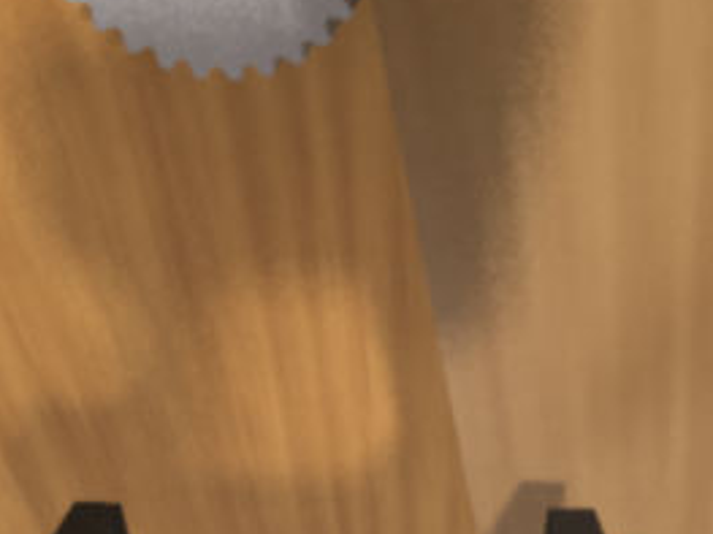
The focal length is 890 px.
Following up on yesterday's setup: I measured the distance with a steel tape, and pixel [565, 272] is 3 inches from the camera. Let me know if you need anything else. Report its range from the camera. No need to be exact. 3 inches
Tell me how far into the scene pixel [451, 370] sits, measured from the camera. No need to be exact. 3 inches
